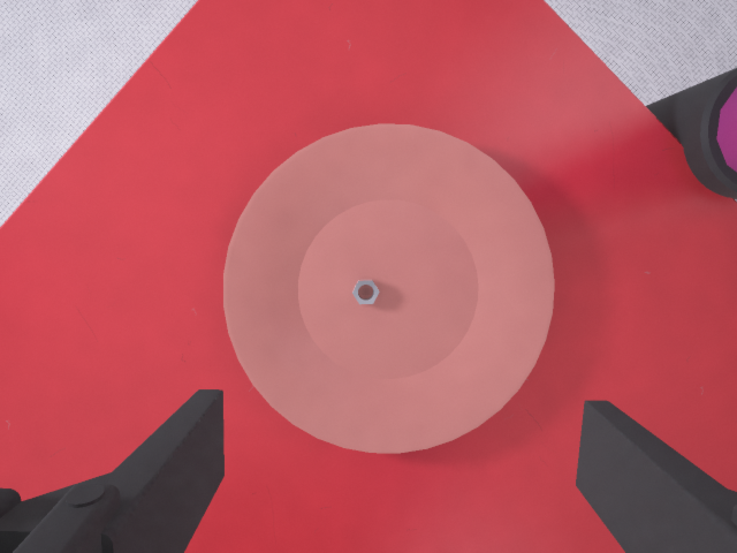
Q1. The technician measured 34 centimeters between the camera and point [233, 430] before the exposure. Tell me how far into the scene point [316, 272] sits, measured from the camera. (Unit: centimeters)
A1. 32.7 centimeters.

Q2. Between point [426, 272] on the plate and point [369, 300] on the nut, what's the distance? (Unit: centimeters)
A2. 4.5 centimeters.

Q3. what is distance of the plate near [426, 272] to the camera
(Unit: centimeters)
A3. 32.9 centimeters.

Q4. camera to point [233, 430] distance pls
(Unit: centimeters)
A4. 34 centimeters.

